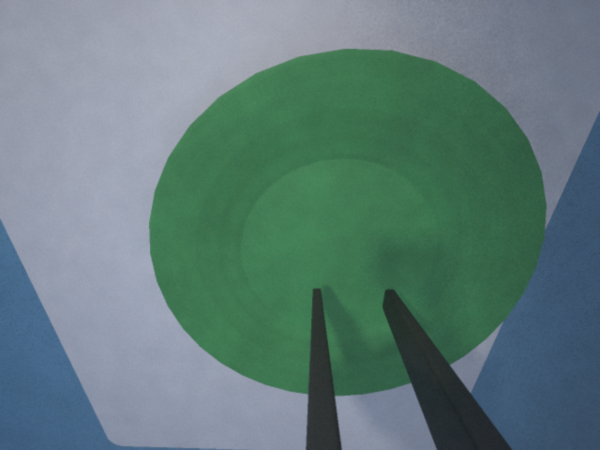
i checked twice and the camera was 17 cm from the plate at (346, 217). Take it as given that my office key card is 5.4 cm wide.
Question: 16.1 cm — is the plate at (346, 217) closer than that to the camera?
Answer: No

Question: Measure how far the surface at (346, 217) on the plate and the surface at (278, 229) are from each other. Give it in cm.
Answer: The surface at (346, 217) on the plate and the surface at (278, 229) are 4.7 cm apart.

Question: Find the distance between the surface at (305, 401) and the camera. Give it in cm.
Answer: The camera sees the surface at (305, 401) at a depth of 25.6 cm.

